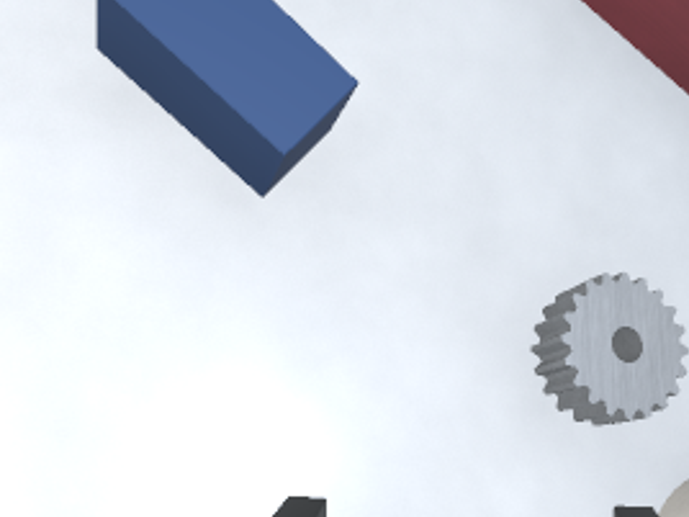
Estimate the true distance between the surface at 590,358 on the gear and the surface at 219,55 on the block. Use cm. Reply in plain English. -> That's roughly 15.5cm.
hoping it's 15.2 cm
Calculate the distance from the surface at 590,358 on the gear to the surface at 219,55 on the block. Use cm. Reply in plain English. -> roughly 15.5cm
